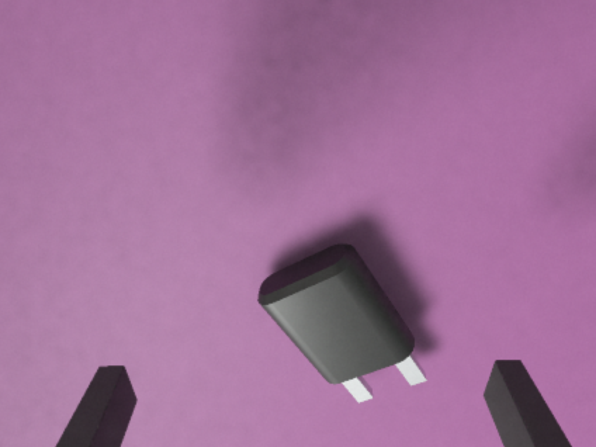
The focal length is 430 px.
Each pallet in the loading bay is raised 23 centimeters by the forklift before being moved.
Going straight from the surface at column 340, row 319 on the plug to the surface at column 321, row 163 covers 5 centimeters.
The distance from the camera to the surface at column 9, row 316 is 16.9 centimeters.
